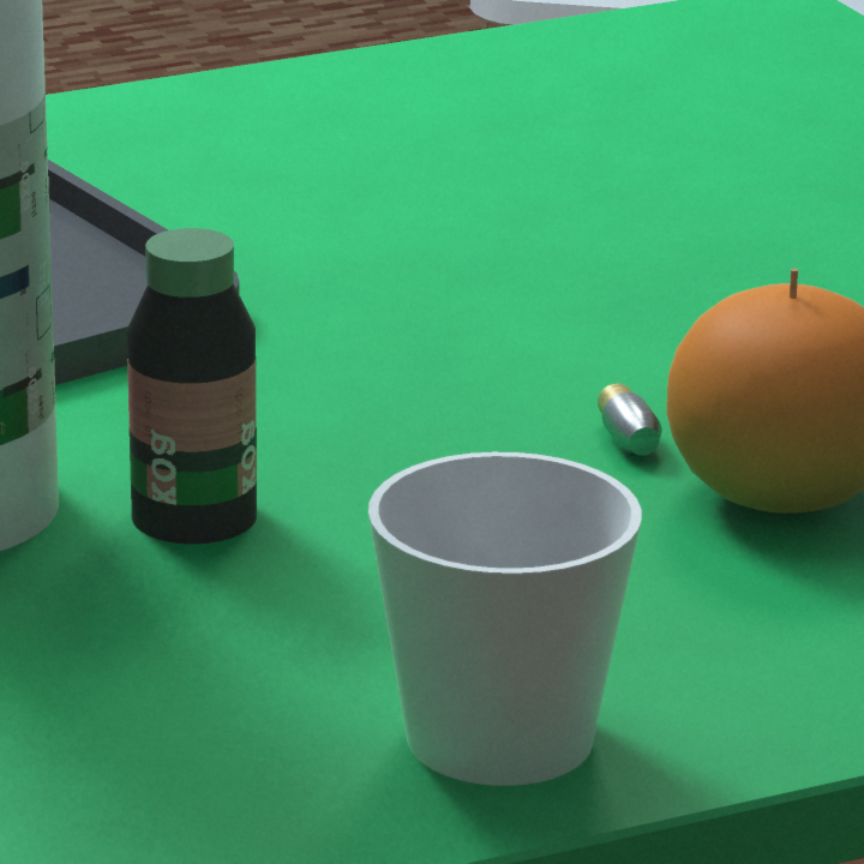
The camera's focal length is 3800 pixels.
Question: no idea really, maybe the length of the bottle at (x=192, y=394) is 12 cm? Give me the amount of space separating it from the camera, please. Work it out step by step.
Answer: Actual span ≈ 10.9 cm
Opposite edges: (189, 228), (194, 542)
Apparent span = sqrt((194 - 189)^2 + (542 - 228)^2) = 314 px
Depth = focal length * actual span / apparent span = 3800 * 10.9 / 314 = 131.9 cm
